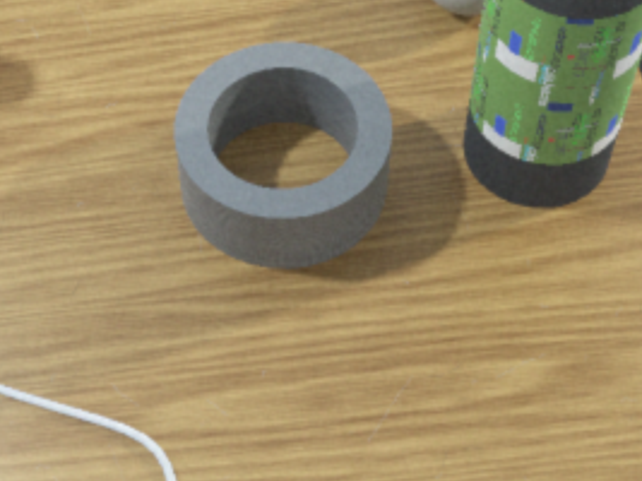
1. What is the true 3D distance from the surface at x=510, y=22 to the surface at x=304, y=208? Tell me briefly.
The surface at x=510, y=22 and the surface at x=304, y=208 are 0.133 meters apart.
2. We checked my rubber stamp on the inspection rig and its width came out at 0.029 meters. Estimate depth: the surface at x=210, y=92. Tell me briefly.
Measured from the camera, the surface at x=210, y=92 is 0.76 meters away.
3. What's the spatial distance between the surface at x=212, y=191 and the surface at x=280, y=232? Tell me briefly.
Between the surface at x=212, y=191 and the surface at x=280, y=232, the distance is 0.039 meters.
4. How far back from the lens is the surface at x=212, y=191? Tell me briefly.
The depth of the surface at x=212, y=191 is 0.729 meters.
